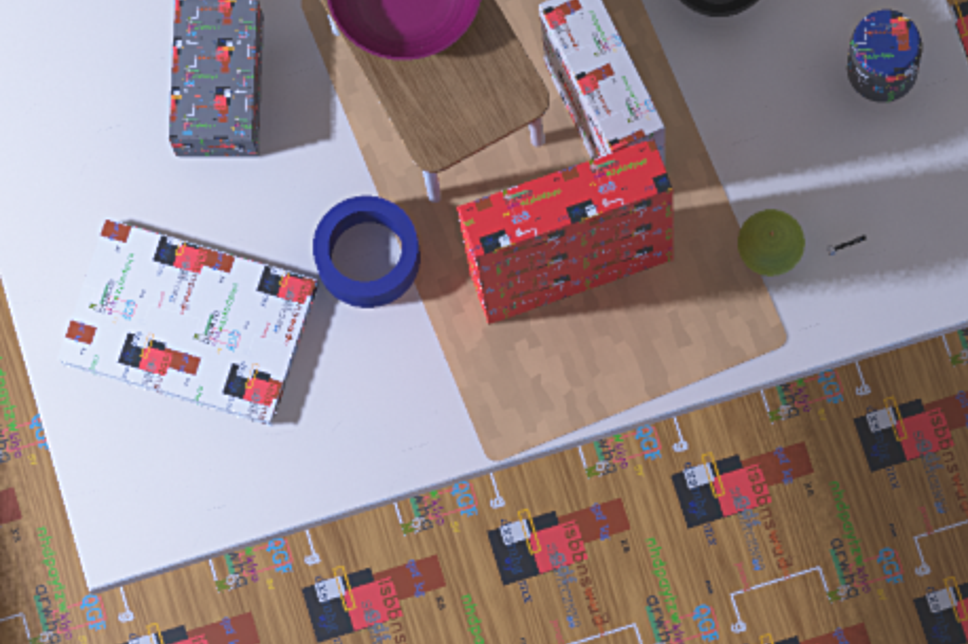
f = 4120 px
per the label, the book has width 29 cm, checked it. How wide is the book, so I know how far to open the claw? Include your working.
Real size = 29.0 cm (from the question)
So the width is 29.0 cm.
